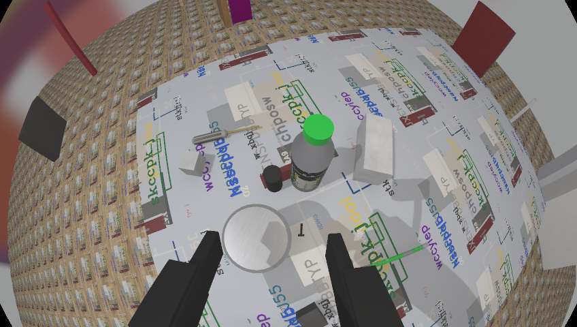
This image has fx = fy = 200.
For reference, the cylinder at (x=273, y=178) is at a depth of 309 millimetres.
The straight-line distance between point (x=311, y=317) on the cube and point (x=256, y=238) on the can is 170 millimetres.
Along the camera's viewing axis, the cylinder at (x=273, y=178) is 309 millimetres out.
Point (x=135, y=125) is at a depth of 1324 millimetres.
